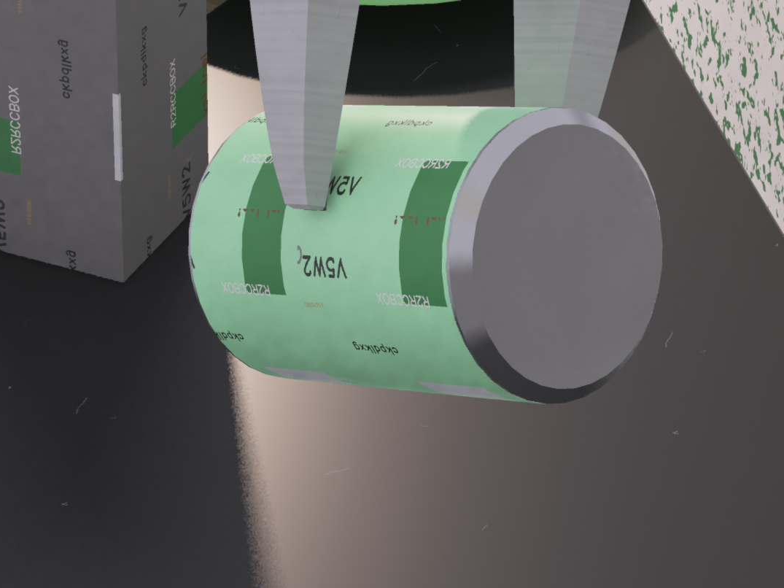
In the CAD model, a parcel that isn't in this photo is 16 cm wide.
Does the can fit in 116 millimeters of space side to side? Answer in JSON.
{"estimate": true}
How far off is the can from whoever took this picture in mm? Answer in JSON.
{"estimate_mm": 894}
